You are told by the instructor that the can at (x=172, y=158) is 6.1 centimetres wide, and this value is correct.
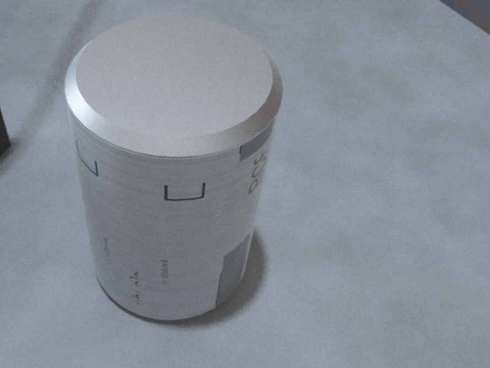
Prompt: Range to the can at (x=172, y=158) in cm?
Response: 15 centimetres.

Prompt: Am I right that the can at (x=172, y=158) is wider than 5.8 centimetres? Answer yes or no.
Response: yes

